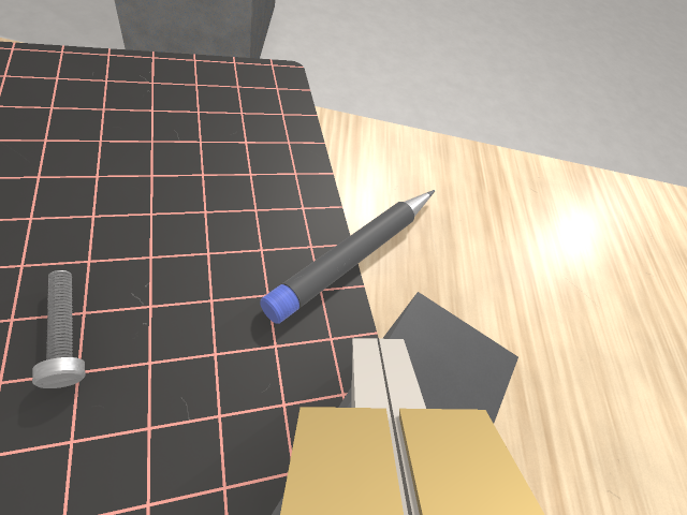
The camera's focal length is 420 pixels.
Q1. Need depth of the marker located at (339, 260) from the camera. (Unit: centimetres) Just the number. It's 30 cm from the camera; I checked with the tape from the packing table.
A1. 30

